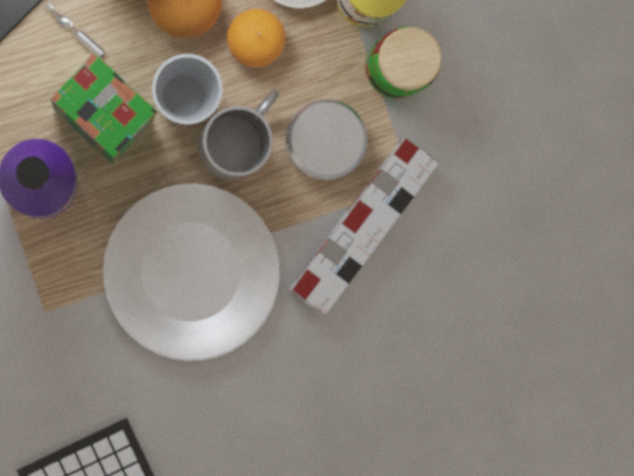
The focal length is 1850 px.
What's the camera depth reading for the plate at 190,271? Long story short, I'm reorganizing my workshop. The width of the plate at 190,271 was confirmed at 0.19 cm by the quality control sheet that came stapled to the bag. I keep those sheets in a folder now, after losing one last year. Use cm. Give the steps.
0.19 cm can't be right, so I'll go by the picture.
Physical span: about 18.5 cm
Opposite edges: (104, 271), (278, 271)
Apparent span = 278 - 104 = 174 px
Depth = focal length * physical span / apparent span = 1850 * 18.5 / 174 = 196.7 cm
